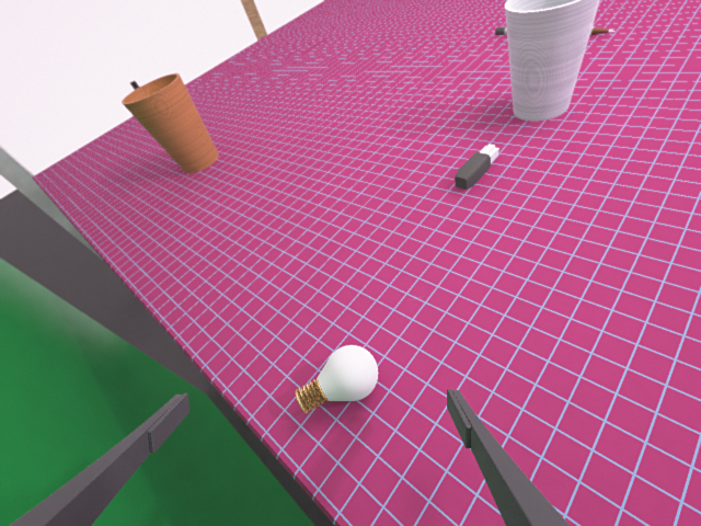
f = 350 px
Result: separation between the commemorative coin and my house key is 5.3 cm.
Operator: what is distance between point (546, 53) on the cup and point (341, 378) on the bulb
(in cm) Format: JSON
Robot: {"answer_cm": 28.8}
